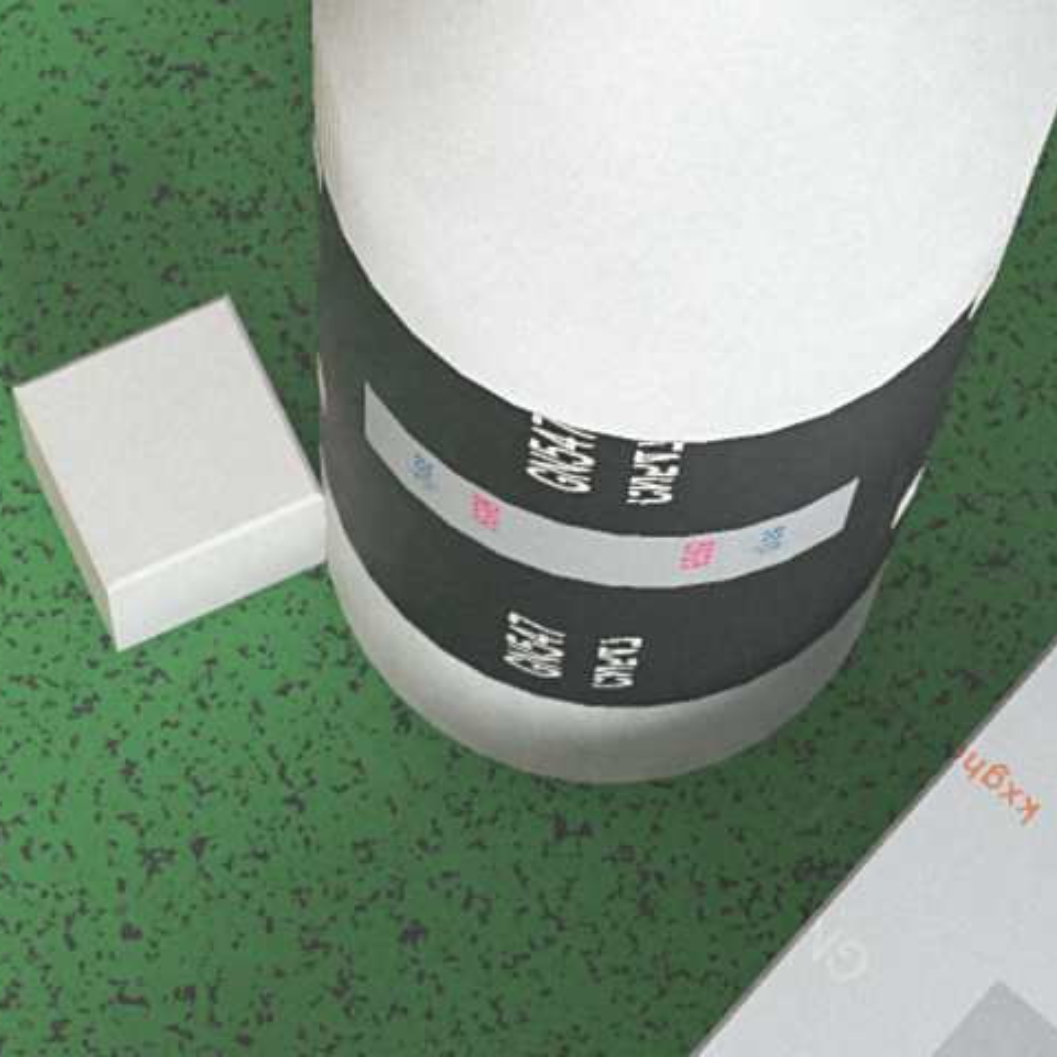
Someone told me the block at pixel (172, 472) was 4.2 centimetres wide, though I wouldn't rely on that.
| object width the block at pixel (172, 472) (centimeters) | 3.4 |
